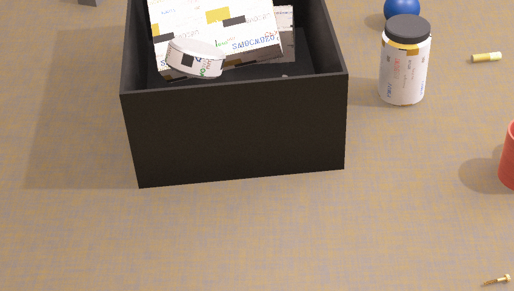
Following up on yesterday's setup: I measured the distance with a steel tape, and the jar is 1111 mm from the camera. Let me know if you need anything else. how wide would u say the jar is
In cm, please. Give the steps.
Depth = 111.1 cm (your figure)
Edges: (380, 58), (427, 61)
Apparent span = √((427 - 380)² + (61 - 58)²) = 47 px
Focal length ≈ 720 px
Real span = depth · apparent span / focal length = 111.1 · 47 / 720 = 7.3 cm
